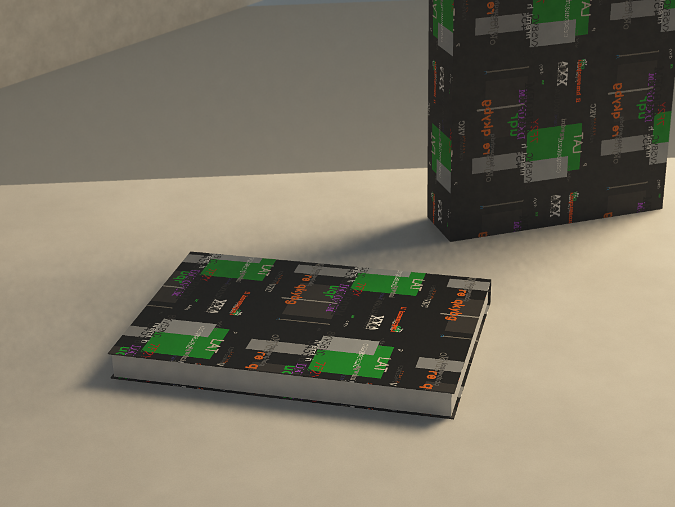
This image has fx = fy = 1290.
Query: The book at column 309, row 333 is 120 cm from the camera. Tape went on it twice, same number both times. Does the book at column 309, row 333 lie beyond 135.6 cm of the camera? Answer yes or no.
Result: no
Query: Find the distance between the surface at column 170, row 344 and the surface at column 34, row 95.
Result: 491.9 cm
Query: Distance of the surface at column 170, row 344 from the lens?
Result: 118.8 cm
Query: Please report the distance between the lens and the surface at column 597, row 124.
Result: 142.6 cm
